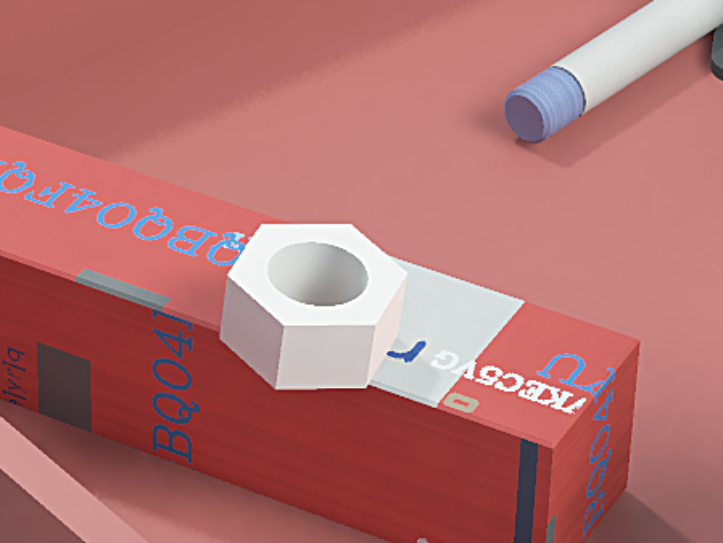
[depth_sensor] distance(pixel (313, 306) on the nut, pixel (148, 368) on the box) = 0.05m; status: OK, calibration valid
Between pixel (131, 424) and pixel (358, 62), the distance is 0.15m.
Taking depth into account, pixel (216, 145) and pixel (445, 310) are 0.12m apart.
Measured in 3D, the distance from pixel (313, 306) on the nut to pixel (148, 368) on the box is 0.05m.
